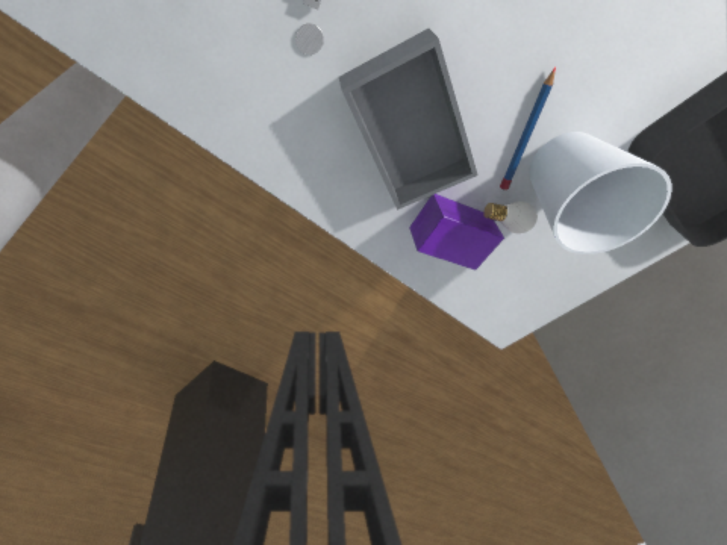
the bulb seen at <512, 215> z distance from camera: 18 inches
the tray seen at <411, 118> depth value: 15 inches
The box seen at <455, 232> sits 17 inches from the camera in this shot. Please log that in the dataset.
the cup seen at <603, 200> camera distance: 17 inches
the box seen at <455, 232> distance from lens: 17 inches
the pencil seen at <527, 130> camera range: 16 inches
